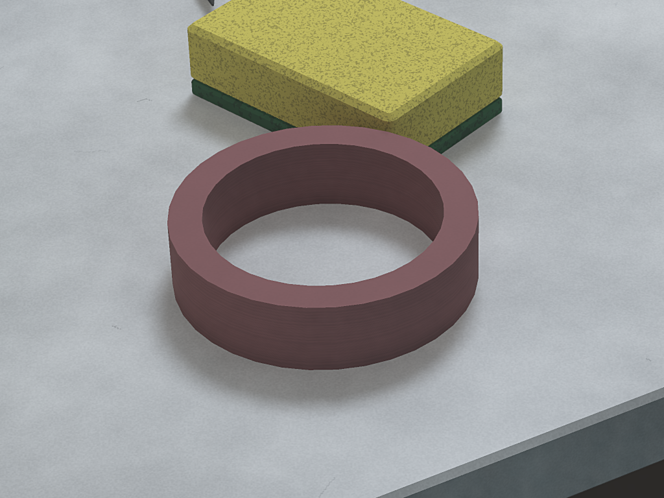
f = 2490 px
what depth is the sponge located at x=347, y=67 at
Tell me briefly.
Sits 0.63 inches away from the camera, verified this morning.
Roughly 33.1 inches. The 0.63 inches figure must have the wrong number or unit.
